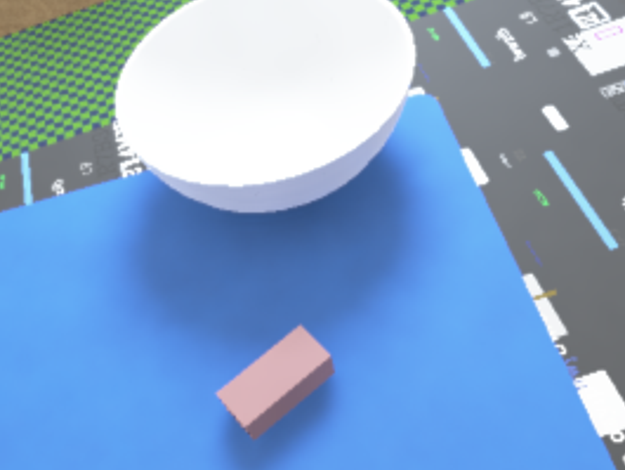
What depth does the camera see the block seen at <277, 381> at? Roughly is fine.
12 inches

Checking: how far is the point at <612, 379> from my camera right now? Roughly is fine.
12 inches

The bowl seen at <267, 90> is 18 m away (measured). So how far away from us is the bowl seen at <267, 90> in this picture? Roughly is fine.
I think there's been a mix-up: it looks like 18 inches, not 18 m.

